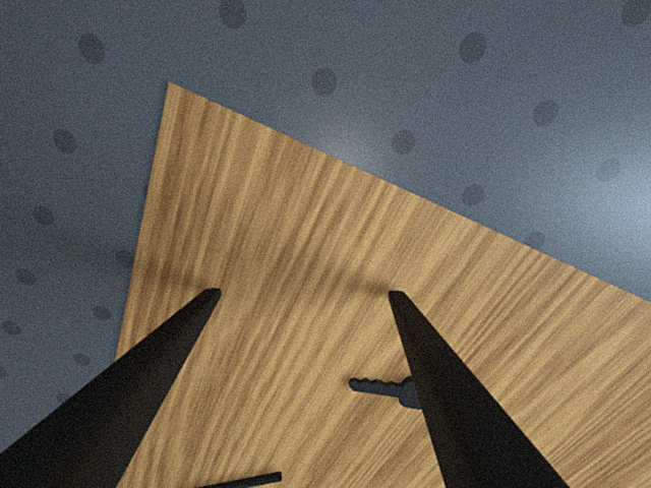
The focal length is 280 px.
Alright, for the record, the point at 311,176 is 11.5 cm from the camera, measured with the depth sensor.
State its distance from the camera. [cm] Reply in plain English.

The stated value is 11.5 centimeters.

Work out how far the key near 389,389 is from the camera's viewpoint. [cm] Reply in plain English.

That's 15.5 centimeters.

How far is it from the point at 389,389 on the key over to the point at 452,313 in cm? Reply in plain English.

5.6 centimeters

